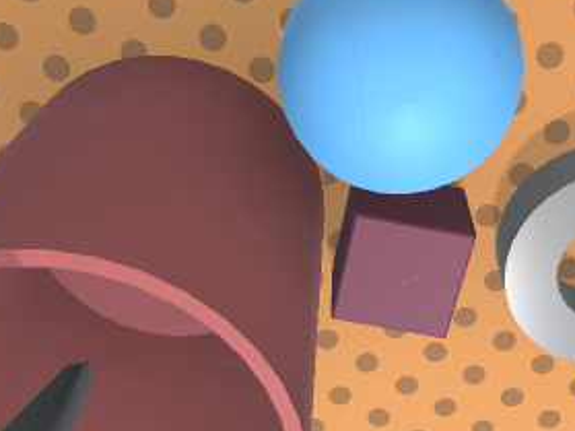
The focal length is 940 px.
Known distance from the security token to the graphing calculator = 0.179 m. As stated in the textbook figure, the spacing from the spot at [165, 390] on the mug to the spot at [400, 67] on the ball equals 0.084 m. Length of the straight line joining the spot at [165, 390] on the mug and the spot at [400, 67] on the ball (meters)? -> 0.084
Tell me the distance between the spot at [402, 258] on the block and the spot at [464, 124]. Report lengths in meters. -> 0.036
